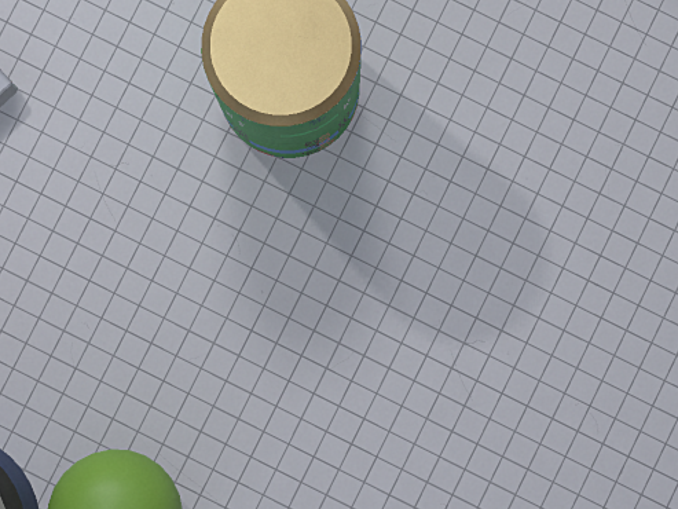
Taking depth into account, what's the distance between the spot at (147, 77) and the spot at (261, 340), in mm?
roughly 135 mm
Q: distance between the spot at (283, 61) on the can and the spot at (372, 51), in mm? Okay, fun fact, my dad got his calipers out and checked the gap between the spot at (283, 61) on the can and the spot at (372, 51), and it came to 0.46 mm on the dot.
It looks closer to 130 mm, so I'd double-check that 0.46 mm.
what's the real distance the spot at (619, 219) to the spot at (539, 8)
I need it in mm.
Estimated: 107 mm.
